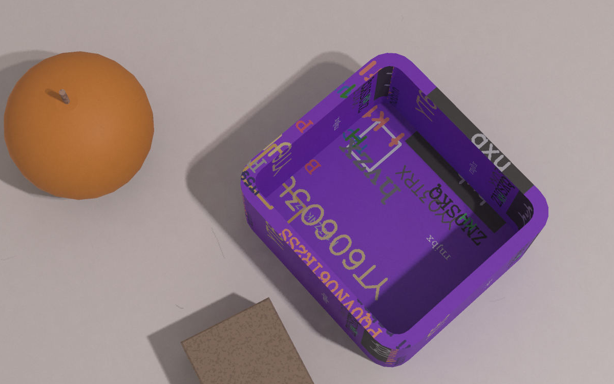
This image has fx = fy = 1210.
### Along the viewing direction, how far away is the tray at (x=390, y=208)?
about 0.54m

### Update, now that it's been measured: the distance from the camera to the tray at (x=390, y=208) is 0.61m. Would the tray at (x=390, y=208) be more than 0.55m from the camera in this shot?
yes

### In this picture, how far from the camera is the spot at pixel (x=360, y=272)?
about 0.6m

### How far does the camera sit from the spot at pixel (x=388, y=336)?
about 0.54m

